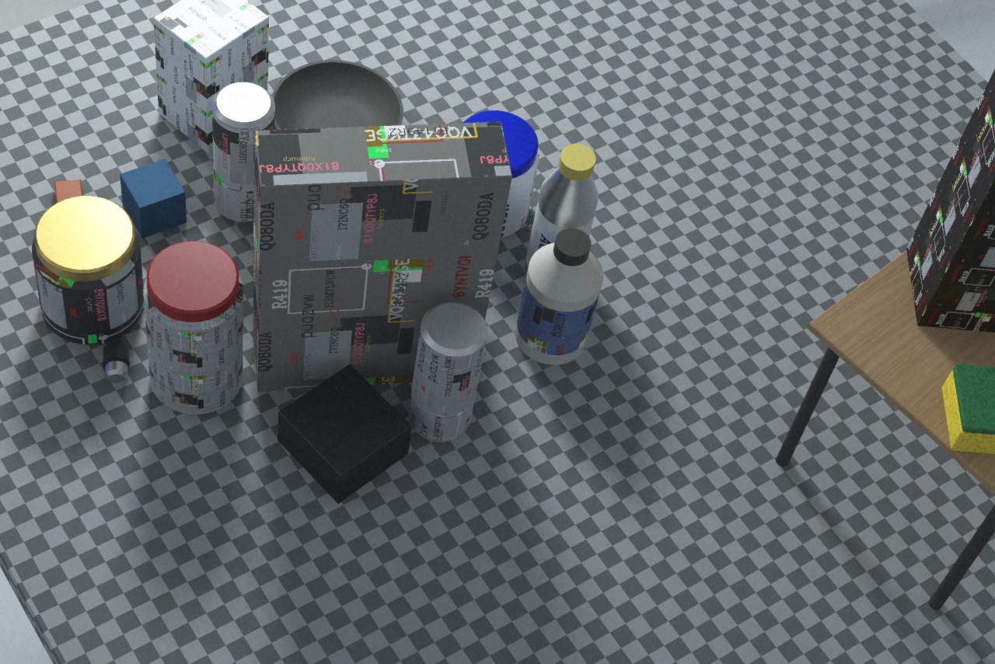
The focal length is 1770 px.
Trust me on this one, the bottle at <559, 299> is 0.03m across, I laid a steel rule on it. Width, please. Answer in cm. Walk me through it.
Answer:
Actual size = 3.0 cm, as given
Answer: 3.0 cm
